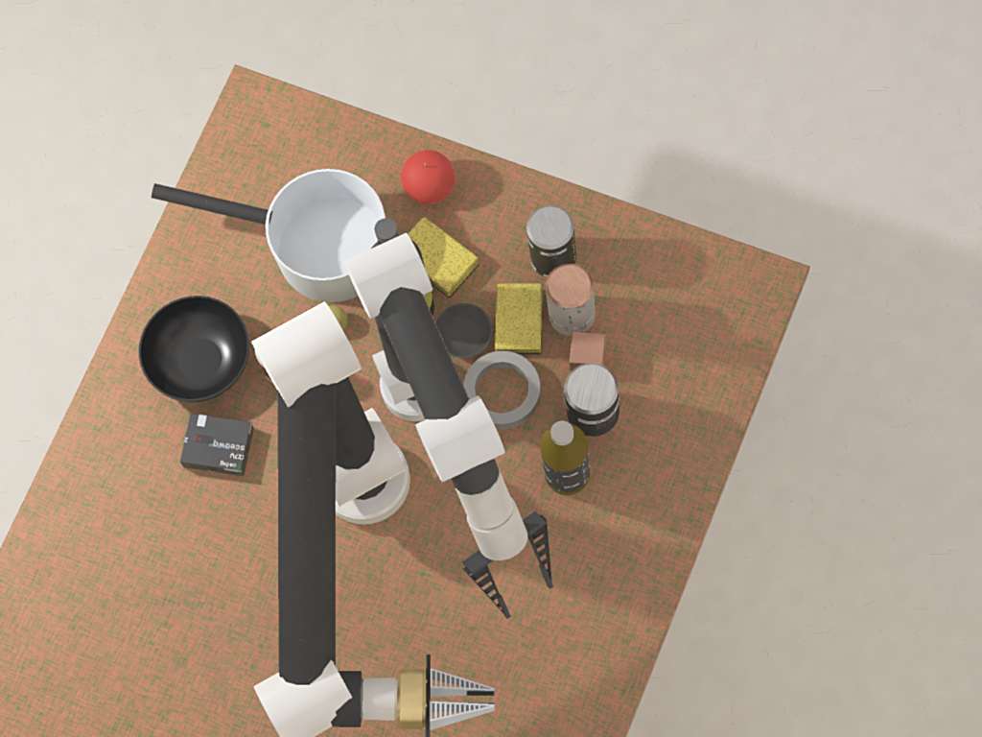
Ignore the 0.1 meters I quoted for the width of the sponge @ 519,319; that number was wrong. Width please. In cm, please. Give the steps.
Depth ~ 332.5 cm
Opposite edges: (495, 318), (540, 319)
Size in the image = sqrt((540 - 495)**2 + (319 - 318)**2) = 45 px
Focal length ~ 2340 px
Real size = depth * size in the image / focal length = 332.5 * 45 / 2340 = 6.4 cm
